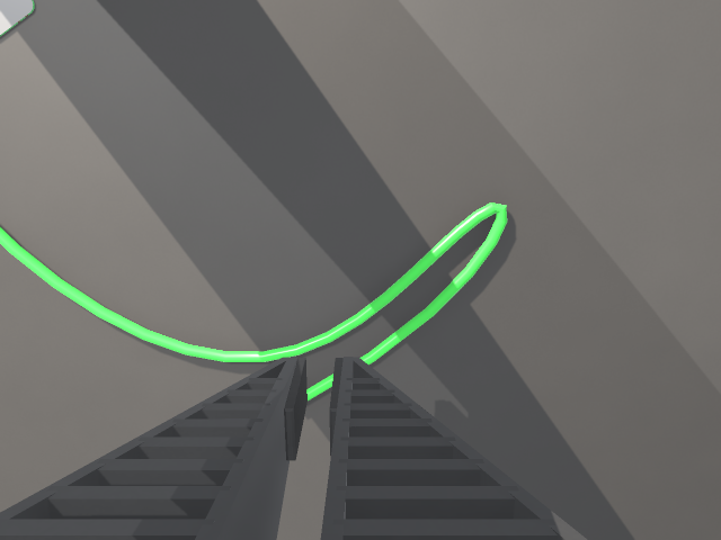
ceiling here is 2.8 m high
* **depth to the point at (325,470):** 0.218 m.
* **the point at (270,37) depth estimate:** 0.171 m.
